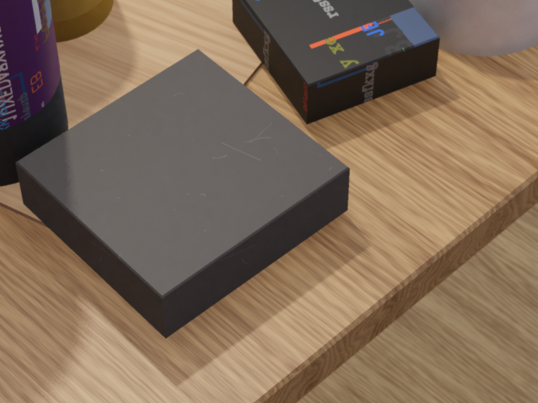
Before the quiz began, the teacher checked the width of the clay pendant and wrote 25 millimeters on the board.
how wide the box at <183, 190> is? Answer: 121 millimeters
